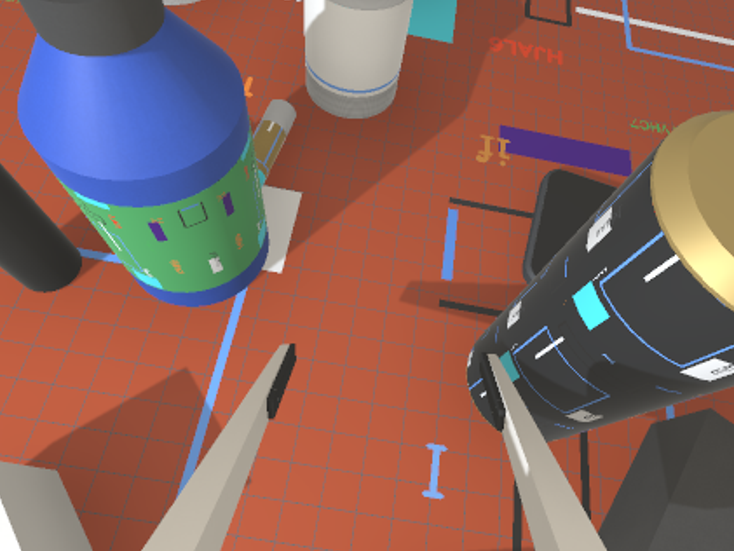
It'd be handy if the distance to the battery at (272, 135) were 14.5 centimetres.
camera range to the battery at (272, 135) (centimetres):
23.7
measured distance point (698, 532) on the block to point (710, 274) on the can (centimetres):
12.1
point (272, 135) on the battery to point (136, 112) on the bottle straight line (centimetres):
11.6
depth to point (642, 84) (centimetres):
30.1
